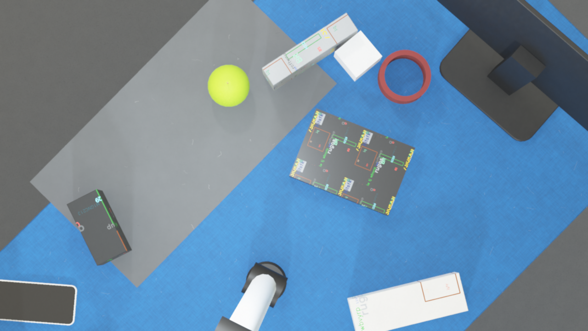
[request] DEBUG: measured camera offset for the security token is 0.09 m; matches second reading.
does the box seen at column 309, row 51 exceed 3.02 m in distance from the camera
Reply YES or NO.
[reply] NO.
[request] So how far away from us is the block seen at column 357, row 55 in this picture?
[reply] 2.4 m.
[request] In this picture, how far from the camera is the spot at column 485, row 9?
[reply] 2.16 m.
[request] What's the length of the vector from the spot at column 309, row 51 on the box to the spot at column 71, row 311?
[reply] 0.65 m.
